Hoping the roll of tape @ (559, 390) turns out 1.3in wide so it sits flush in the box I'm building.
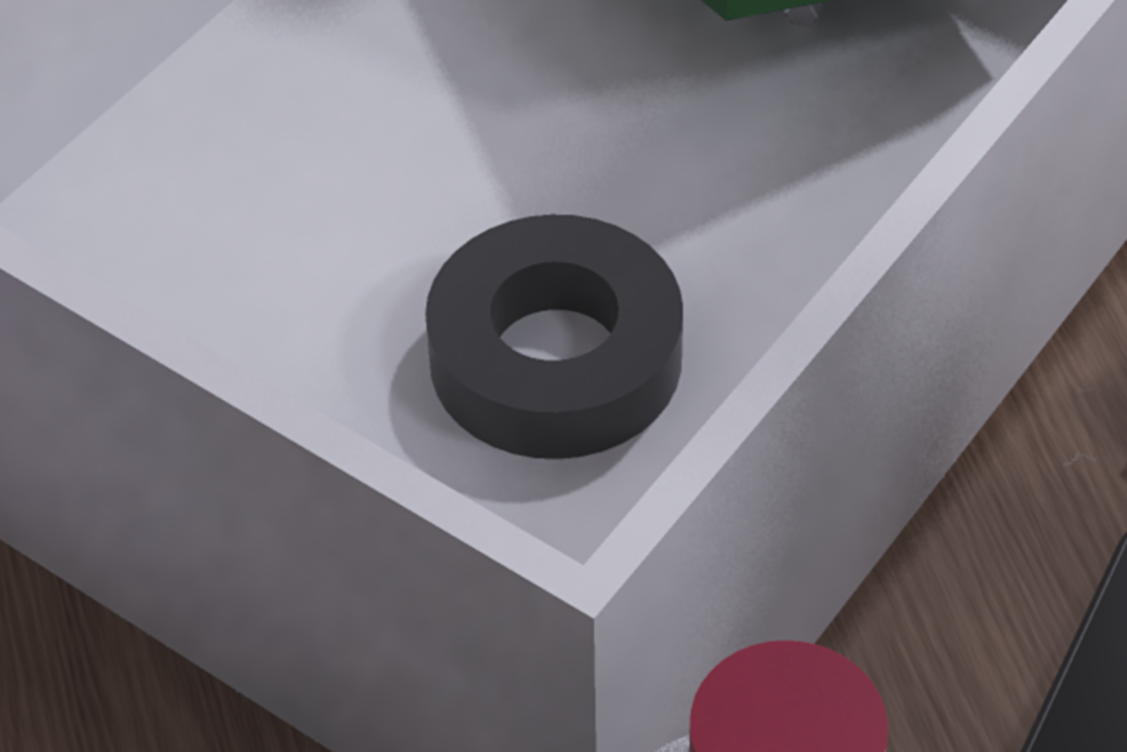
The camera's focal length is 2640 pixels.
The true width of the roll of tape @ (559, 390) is 2.5in.
